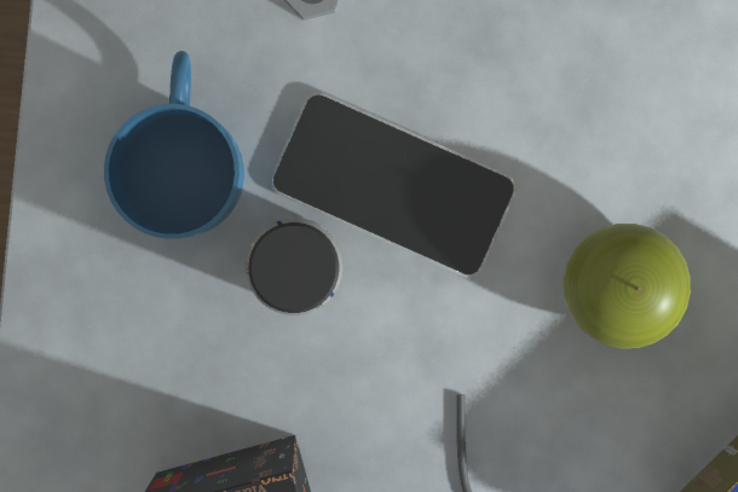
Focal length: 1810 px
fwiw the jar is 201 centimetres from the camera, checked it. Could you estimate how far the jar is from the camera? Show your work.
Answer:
Depth = 201.0 cm (your figure)
There's nothing to calculate: the depth is 201.0 cm.
